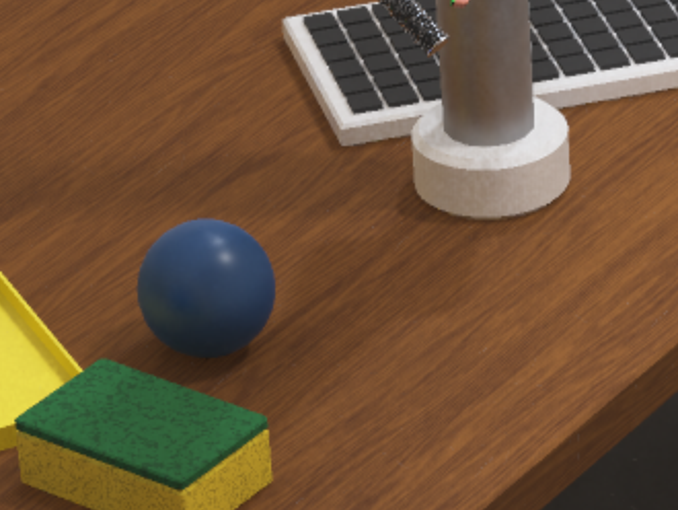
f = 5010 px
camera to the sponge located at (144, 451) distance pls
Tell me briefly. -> In camera coordinates, the sponge located at (144, 451) has a depth of 228 centimetres.
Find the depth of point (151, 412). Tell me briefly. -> Point (151, 412) sits 231 centimetres from the camera.
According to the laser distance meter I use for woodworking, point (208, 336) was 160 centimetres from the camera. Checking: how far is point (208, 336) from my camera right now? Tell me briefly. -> The range from the camera to point (208, 336) is 160 centimetres.
